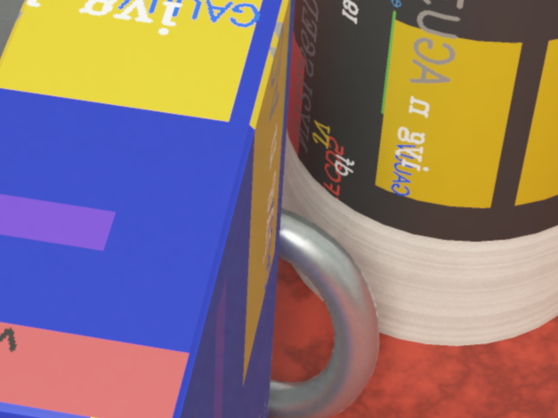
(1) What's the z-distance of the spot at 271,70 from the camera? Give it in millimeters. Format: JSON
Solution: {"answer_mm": 259}
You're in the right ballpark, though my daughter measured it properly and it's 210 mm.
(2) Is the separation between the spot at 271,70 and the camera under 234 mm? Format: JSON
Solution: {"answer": true}
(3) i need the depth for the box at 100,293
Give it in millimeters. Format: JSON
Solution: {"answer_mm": 183}
